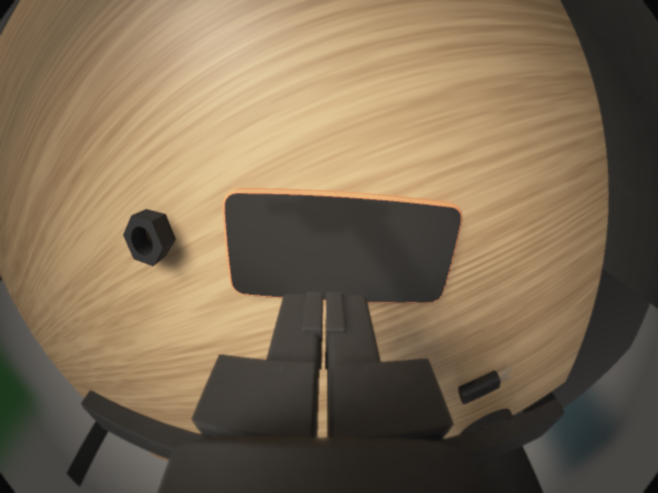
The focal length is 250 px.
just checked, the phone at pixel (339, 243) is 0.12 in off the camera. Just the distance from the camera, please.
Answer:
That 0.12 in doesn't fit this picture. I'd estimate 5.5 in.
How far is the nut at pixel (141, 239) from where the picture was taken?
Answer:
Maybe 5.5 in.
